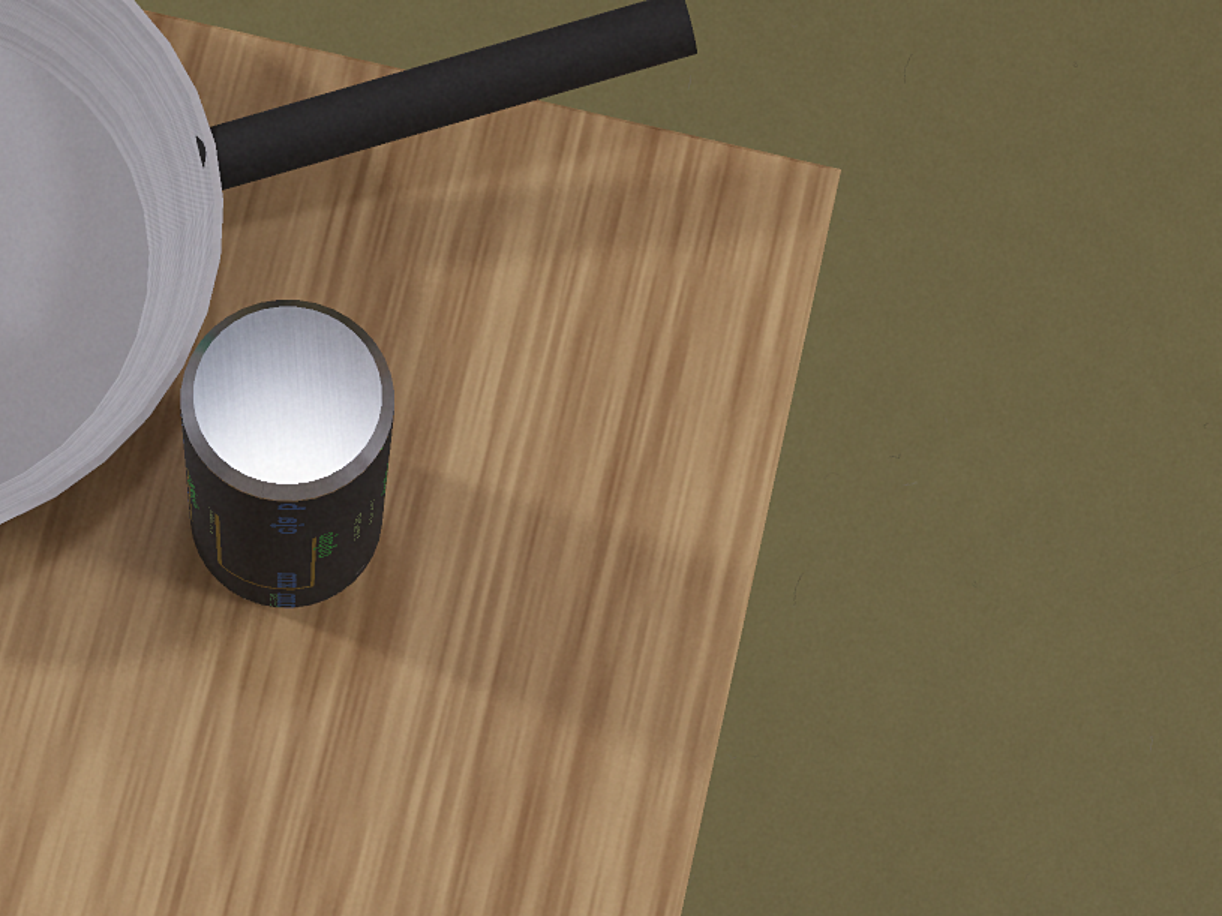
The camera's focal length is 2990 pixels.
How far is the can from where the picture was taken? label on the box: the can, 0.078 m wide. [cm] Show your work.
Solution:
Physical size: about 7.8 cm (from the question)
Endpoints: (185, 454), (389, 454)
Size in pixels = 389 - 185 = 204 px
Depth = focal length * physical size / size in pixels = 2990 * 7.8 / 204 = 114.3 cm
